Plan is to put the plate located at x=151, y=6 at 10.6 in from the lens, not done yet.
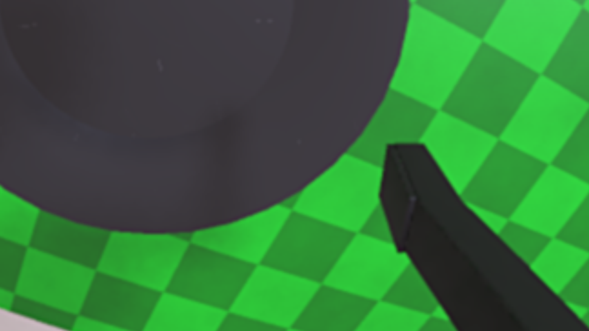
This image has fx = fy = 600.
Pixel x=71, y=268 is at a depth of 12.6 in.
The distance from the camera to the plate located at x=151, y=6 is 9.6 in.
